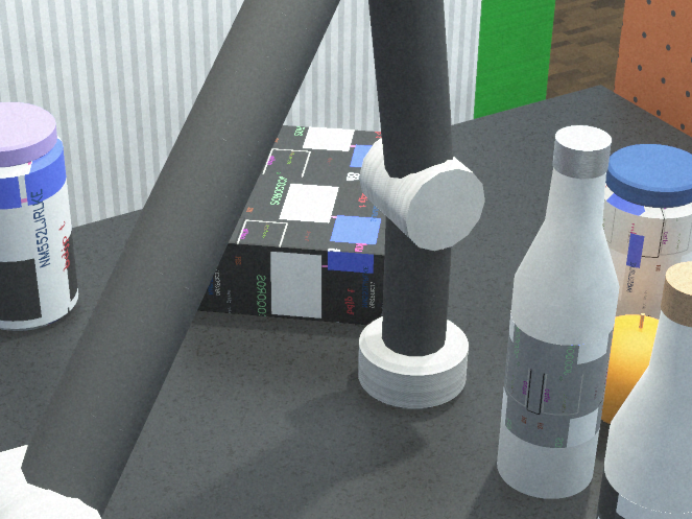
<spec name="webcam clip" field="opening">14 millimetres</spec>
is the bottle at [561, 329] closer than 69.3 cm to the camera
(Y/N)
N
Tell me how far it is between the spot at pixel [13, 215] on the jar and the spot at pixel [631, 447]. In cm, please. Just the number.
47
